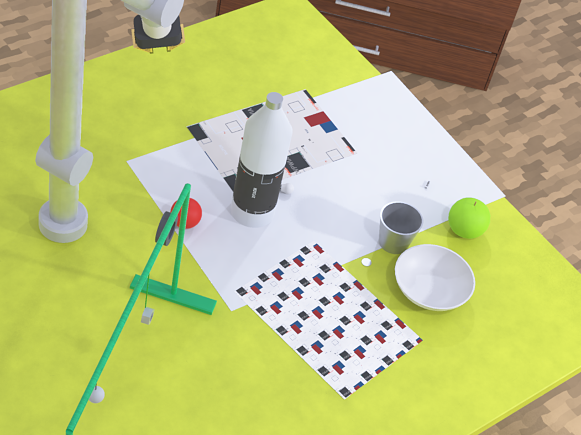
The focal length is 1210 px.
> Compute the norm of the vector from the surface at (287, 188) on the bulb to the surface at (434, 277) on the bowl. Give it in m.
0.34
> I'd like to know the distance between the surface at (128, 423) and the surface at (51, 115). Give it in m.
0.54
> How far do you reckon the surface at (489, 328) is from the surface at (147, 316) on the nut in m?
0.7
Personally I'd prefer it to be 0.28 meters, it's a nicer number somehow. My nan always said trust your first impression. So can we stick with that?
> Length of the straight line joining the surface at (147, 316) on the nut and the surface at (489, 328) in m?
0.7
